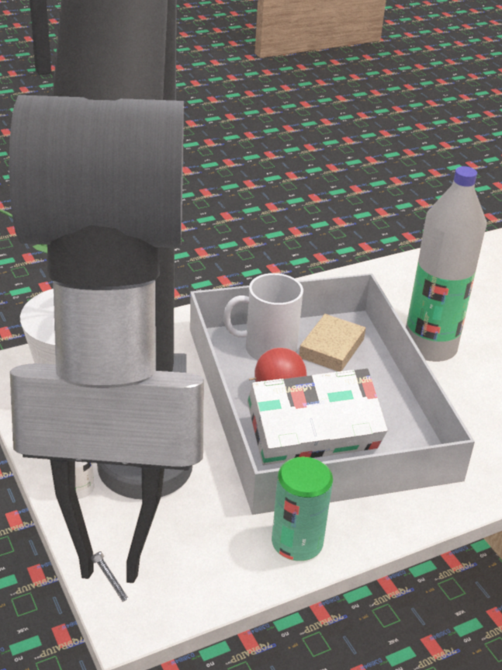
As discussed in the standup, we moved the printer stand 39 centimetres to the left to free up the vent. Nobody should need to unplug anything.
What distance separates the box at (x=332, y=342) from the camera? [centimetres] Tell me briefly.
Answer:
The distance between the lens and the box at (x=332, y=342) is 155.3 centimetres.
